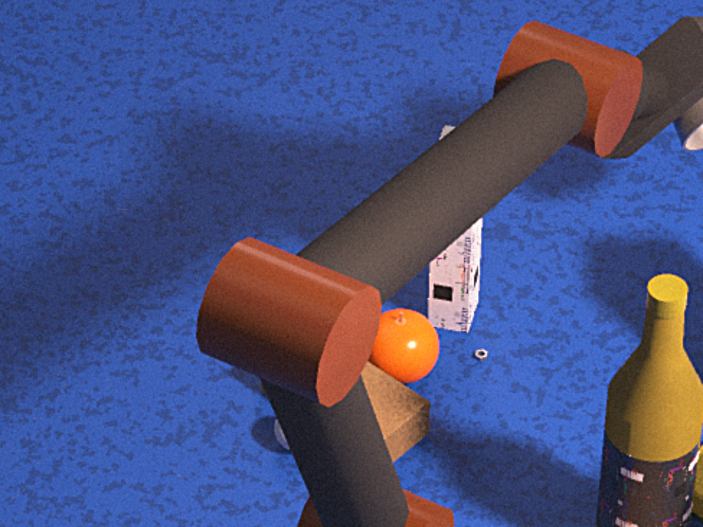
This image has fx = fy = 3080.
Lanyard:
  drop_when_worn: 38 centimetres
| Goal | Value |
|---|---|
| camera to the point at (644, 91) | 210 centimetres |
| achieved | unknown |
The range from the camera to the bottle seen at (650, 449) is 239 centimetres.
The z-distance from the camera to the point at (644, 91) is 248 centimetres.
